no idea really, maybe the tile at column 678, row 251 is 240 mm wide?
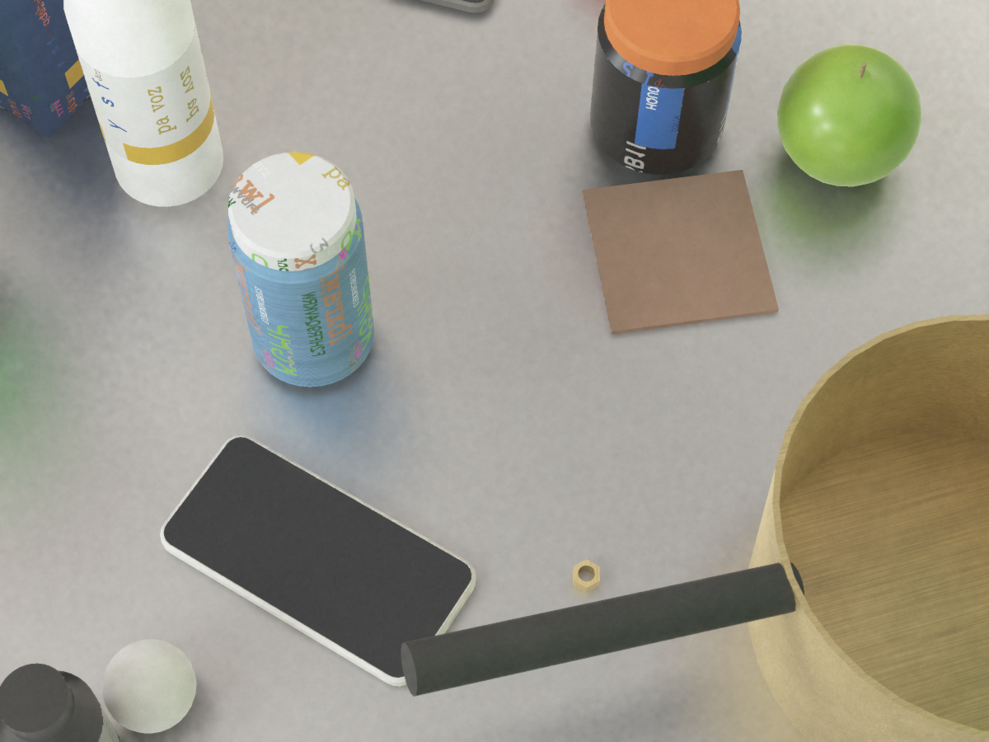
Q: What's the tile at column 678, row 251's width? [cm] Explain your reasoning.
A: Depth ≈ 98.9 cm
Edges: (597, 262), (760, 240)
Apparent size = √((760 − 597)² + (262 − 240)²) = 164 px
Focal length ≈ 1850 px
Physical size = depth × apparent size ÷ focal length = 98.9 × 164 ÷ 1850 = 8.8 cm
